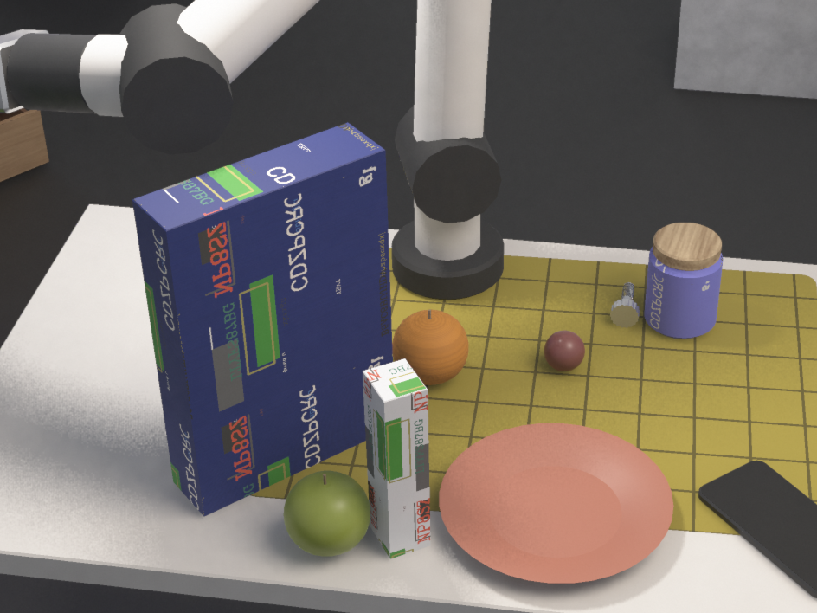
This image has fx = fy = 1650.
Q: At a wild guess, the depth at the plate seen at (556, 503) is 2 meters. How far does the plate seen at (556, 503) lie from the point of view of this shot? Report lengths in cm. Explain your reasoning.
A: Physical size: about 20.3 cm
Opposite edges: (439, 503), (672, 503)
Size in pixels = 672 - 439 = 233 px
Distance = focal length * physical size / size in pixels = 1650 * 20.3 / 233 = 143.8 cm
